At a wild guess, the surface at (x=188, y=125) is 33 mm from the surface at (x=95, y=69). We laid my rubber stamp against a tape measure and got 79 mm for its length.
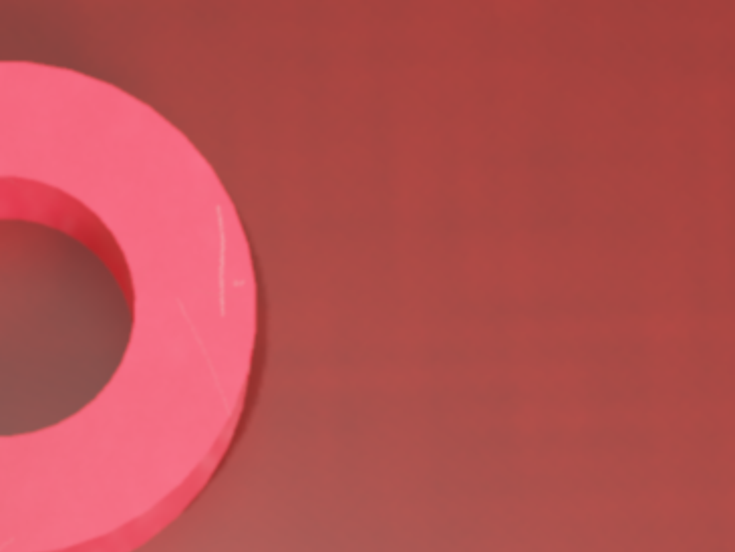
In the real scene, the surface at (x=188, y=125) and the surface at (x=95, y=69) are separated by 14 mm, point to point.
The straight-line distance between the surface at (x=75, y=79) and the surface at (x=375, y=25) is 44 mm.
